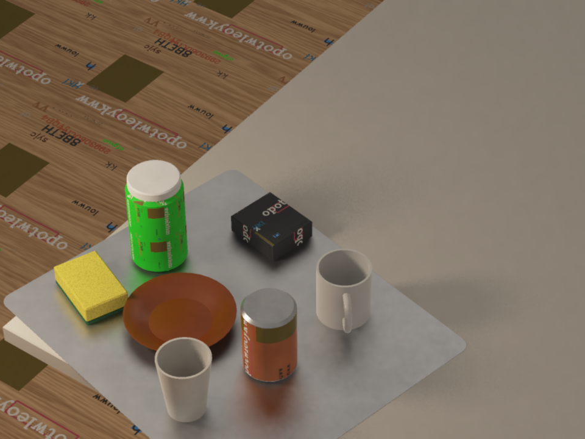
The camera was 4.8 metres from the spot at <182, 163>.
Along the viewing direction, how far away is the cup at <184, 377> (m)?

About 2.8 metres

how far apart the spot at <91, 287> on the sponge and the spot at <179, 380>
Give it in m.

About 0.3 metres

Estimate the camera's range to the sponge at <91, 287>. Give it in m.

About 3.1 metres

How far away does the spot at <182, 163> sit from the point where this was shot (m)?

4.8 metres

